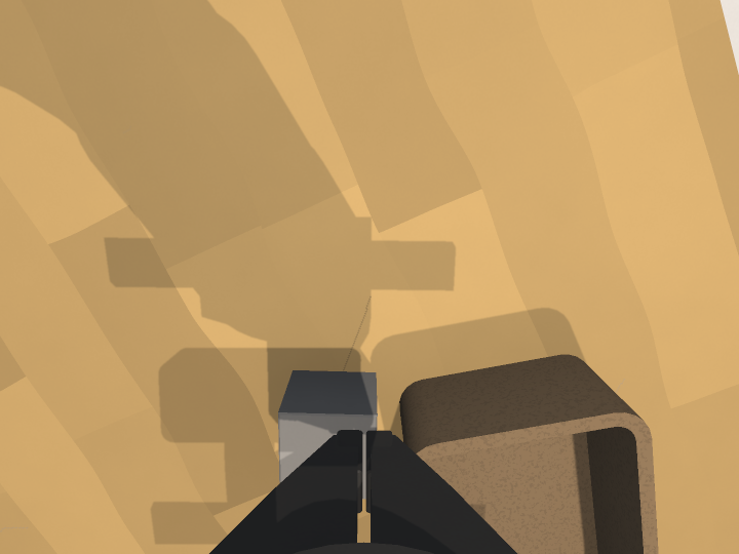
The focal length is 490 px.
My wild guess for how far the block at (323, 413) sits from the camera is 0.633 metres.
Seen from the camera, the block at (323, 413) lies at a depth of 0.161 metres.
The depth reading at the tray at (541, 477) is 0.201 metres.
